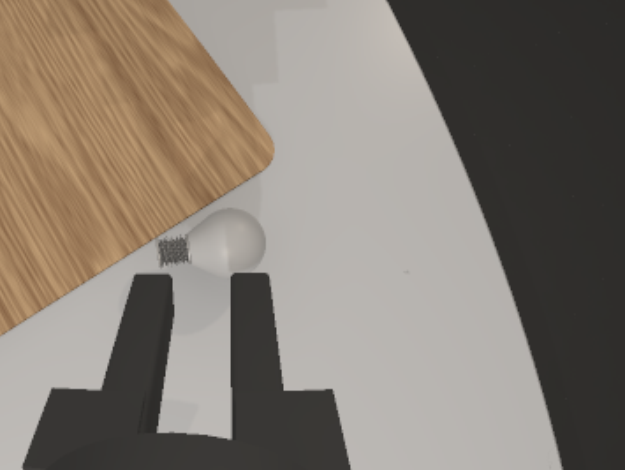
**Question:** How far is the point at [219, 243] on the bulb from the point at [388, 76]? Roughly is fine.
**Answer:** 5 inches

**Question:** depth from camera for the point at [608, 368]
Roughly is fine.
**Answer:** 48 inches

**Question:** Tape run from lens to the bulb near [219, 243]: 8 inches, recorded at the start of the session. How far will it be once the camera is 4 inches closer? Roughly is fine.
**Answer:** 4 inches

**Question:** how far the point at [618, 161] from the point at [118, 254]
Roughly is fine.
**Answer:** 60 inches

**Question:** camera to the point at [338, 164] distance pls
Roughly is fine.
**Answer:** 10 inches

